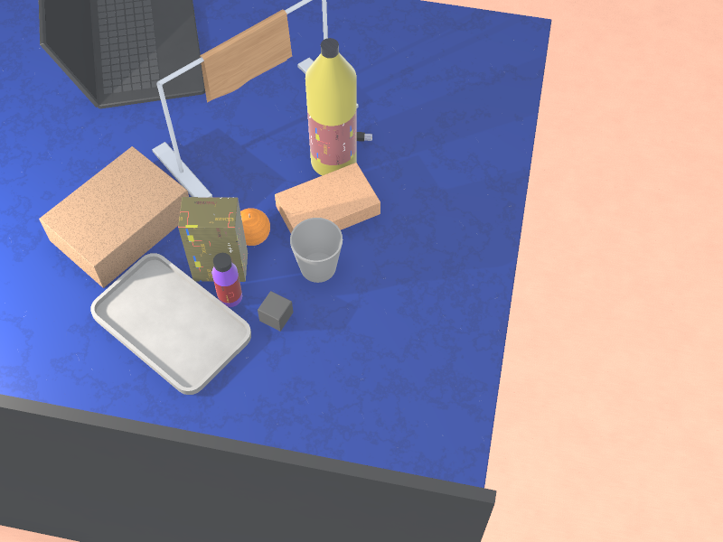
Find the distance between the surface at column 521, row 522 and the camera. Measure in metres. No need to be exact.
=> Approx. 2.2 metres
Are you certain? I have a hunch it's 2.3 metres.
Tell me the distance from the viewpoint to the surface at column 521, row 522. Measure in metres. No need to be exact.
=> Approx. 2.2 metres
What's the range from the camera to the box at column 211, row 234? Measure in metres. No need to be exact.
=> Approx. 1.6 metres
